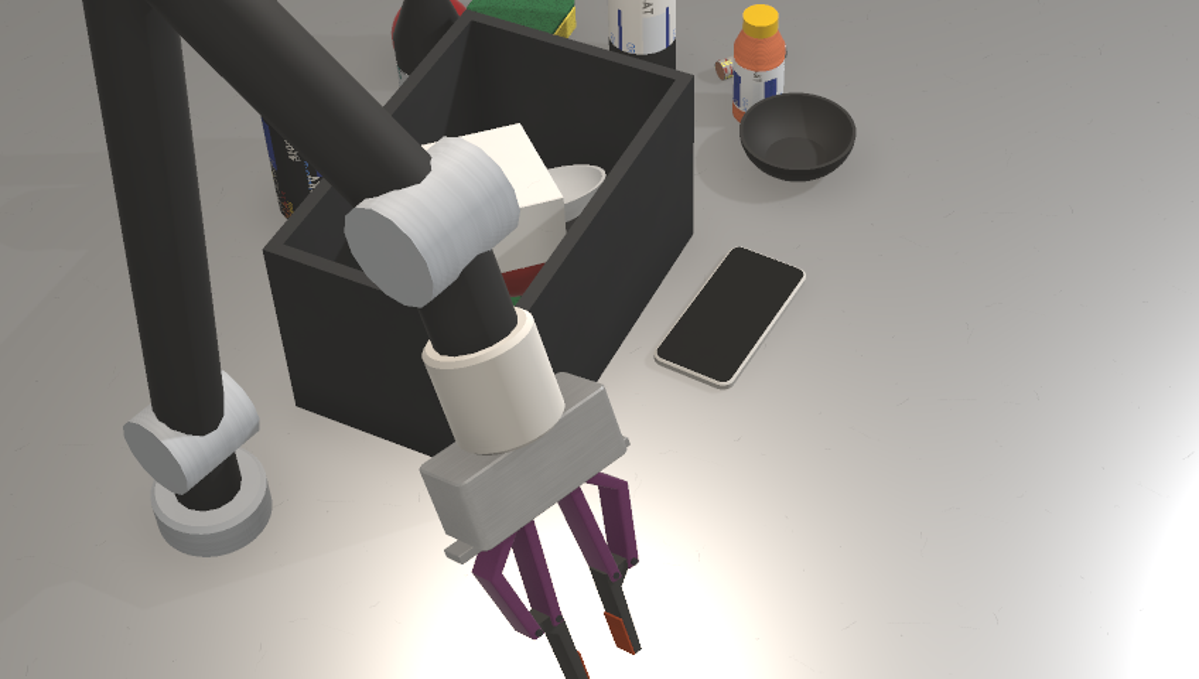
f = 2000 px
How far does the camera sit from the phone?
about 1.58 m
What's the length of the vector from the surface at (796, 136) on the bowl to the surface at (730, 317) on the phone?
about 0.23 m
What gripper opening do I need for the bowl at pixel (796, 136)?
about 0.1 m
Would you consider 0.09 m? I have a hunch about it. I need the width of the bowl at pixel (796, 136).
about 0.1 m
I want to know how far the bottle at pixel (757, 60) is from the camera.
about 1.69 m
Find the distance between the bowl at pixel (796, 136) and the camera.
about 1.73 m
